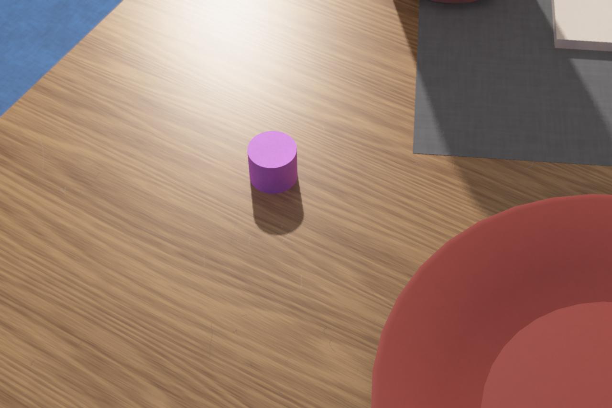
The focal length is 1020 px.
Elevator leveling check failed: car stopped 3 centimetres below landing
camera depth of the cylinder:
50 centimetres
